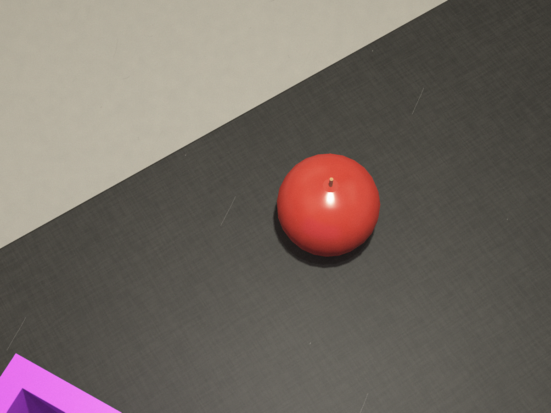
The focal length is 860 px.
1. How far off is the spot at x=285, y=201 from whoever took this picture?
Roughly 59.6 cm
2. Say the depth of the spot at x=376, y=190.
Roughly 60.3 cm
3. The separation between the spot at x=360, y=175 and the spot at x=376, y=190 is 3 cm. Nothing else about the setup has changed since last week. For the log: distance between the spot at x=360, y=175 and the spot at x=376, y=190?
3 cm
